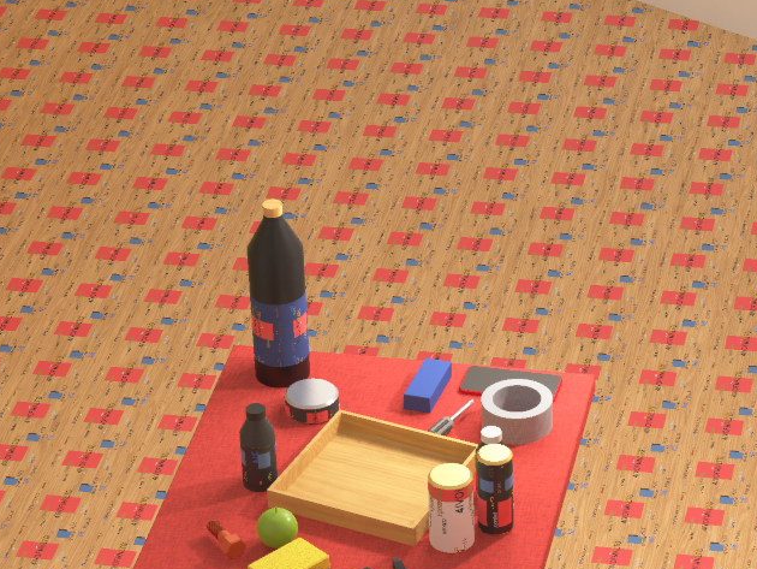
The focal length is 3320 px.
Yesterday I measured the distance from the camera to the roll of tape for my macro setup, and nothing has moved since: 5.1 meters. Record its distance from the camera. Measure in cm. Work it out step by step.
Distance = 510.0 cm (your figure)
Answer: 510.0 cm
